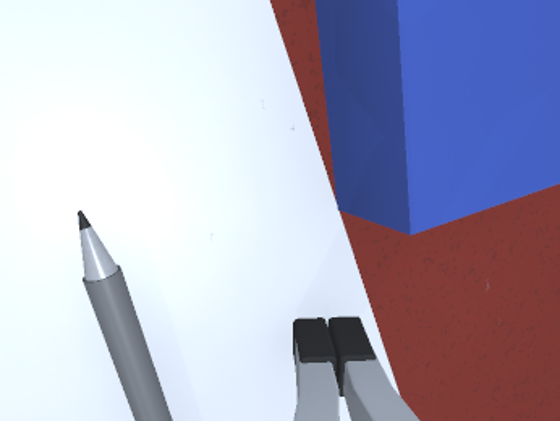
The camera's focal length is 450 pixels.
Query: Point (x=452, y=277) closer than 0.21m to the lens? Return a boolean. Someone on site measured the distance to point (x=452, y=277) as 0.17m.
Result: True.
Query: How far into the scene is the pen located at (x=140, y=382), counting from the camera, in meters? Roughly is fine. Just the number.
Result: 0.11
